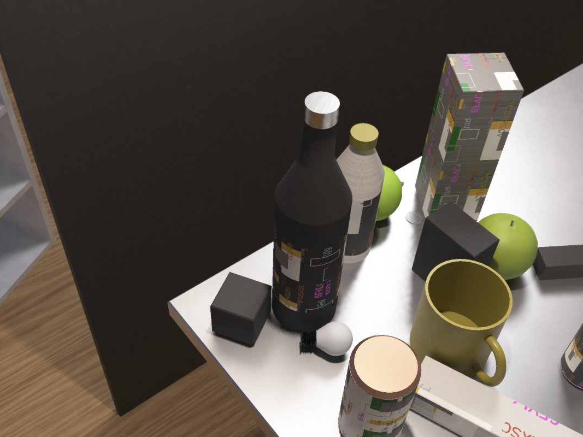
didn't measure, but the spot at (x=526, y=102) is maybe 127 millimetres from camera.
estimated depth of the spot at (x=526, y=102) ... 1089 millimetres
